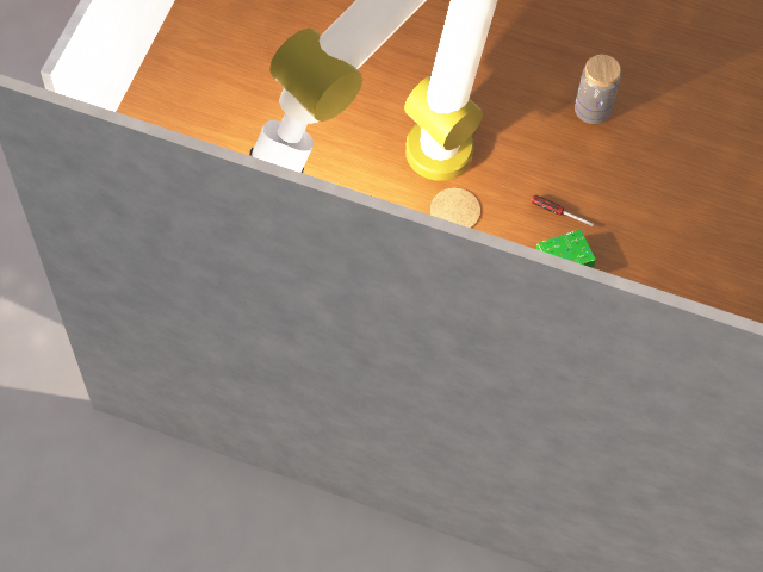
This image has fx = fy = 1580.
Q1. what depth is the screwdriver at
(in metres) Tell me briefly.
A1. Maybe 3.07 m.

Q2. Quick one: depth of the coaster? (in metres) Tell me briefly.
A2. It's about 3.08 m away.

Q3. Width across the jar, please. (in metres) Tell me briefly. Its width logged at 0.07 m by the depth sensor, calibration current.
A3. That's given as 0.07 m.

